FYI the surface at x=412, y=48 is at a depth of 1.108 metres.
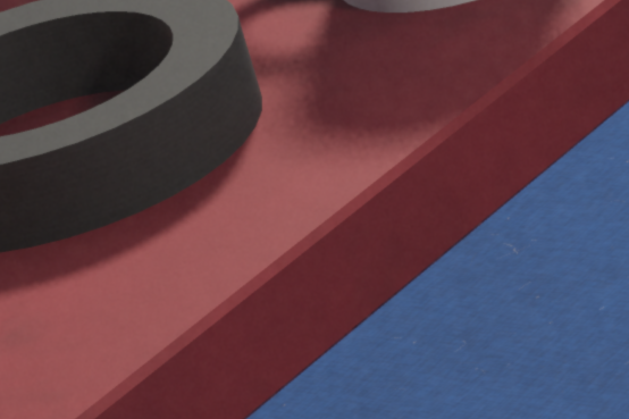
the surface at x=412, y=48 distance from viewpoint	1.108 metres
